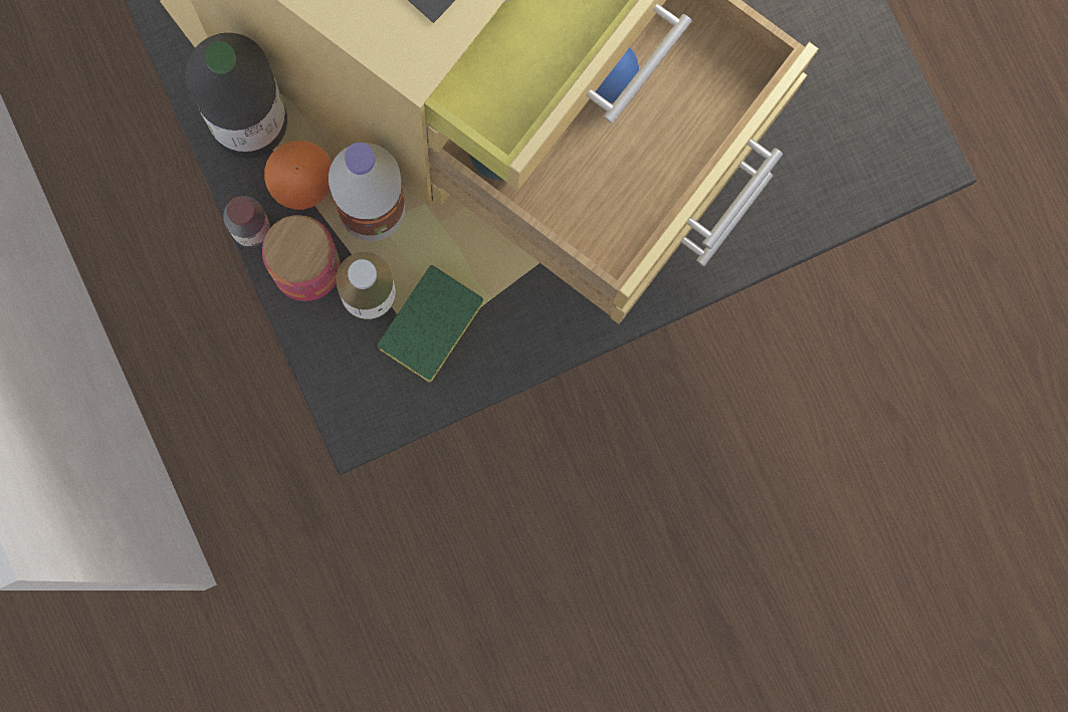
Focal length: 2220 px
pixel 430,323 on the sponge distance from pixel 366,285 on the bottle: 0.15 m.
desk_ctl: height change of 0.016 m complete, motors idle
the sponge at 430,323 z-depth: 2.48 m.
